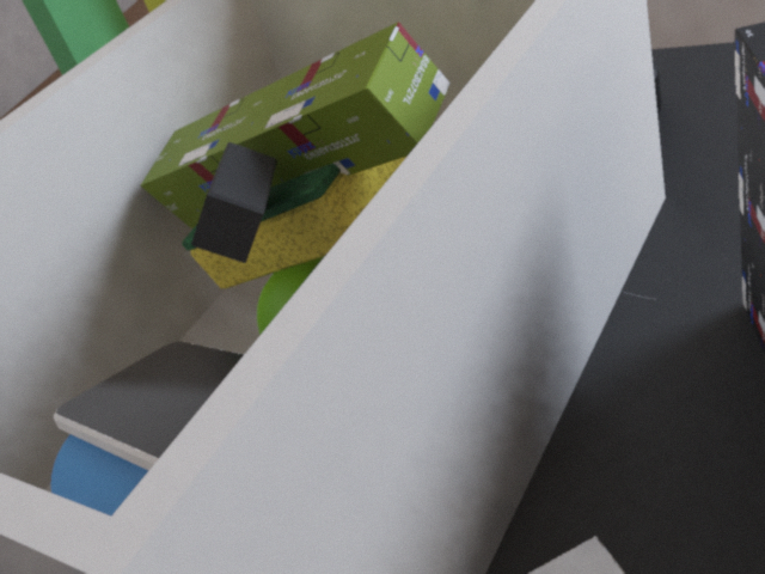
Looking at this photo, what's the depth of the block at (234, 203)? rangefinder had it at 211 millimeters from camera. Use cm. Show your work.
Distance = 21.1 cm (given)
Answer: 21.1 cm
